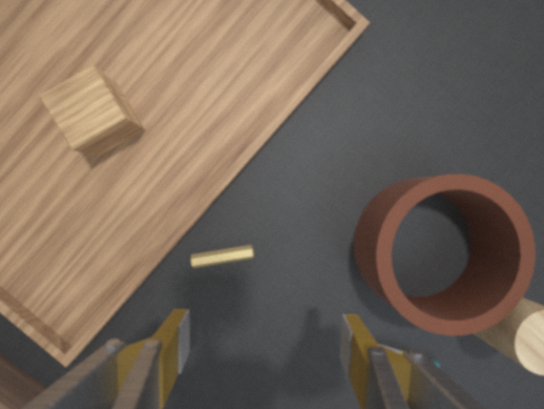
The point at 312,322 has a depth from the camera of 25 cm.
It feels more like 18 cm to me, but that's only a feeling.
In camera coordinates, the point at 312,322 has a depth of 25 cm.
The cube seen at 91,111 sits 20.3 cm from the camera.
